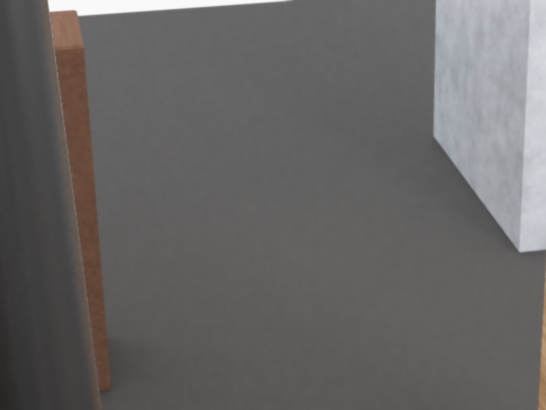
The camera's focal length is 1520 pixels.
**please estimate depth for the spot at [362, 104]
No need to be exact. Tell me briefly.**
The distance between the lens and the spot at [362, 104] is 151 in.

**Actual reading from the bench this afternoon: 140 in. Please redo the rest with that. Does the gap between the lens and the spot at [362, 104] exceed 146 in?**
no

